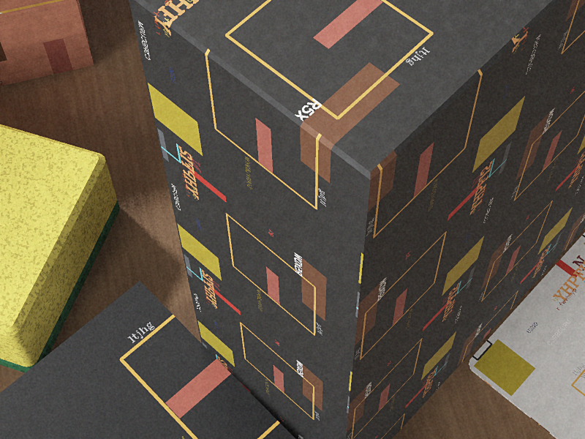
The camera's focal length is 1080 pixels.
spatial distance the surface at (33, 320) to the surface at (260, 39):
19 cm
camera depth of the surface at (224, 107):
21 cm
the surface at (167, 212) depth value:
40 cm
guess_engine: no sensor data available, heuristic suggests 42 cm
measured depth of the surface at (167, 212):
40 cm
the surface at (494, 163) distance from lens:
24 cm
